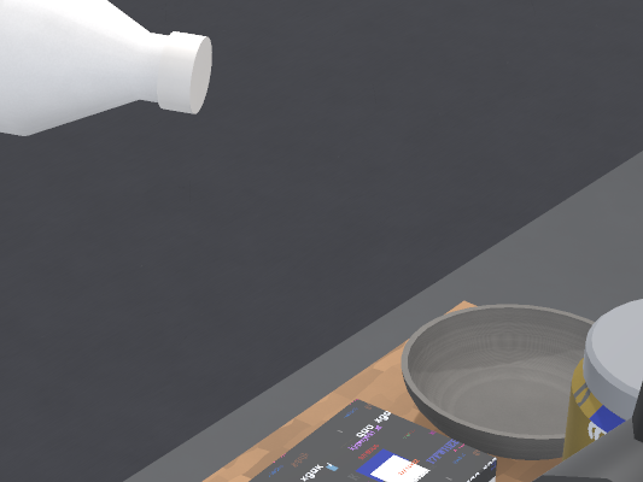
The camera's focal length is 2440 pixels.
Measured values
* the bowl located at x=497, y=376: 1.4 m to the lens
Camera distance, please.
1.4 m.
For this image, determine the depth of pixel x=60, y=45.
1.105 m.
